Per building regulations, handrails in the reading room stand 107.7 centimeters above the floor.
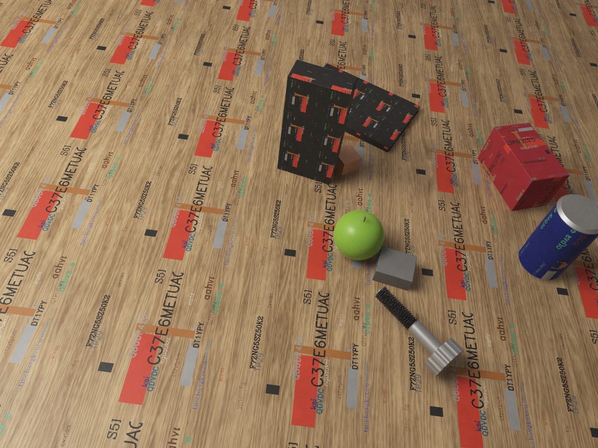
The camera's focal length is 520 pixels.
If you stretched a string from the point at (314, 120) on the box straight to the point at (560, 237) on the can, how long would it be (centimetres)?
36.2
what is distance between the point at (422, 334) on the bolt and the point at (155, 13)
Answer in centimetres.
81.9
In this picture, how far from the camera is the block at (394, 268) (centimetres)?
71.1
